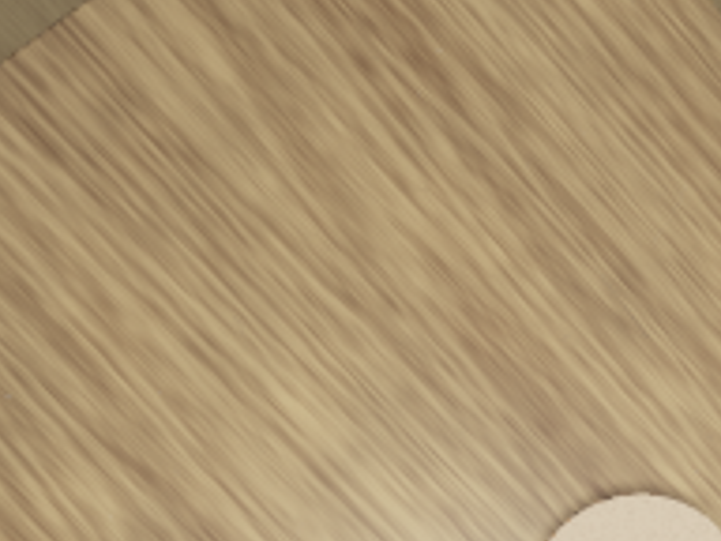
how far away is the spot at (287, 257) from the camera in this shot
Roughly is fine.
38 cm
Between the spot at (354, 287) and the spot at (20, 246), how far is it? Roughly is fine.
11 cm
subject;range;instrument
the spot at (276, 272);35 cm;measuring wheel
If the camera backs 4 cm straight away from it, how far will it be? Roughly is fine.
39 cm
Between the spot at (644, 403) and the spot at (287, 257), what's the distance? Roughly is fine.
13 cm
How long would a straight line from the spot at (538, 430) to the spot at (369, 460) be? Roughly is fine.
6 cm
